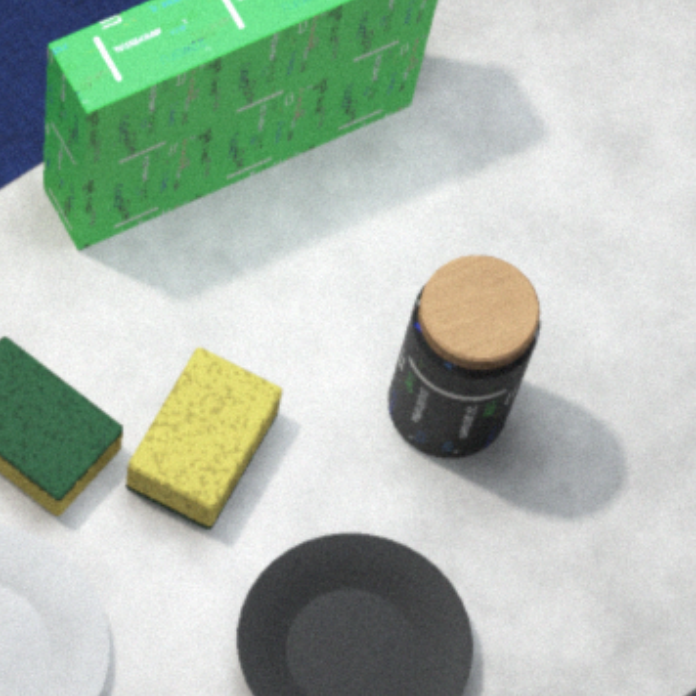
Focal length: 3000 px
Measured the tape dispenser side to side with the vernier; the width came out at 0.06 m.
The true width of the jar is 0.08 m.
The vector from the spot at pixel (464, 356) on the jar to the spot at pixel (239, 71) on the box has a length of 0.24 m.
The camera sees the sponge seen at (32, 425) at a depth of 2.01 m.
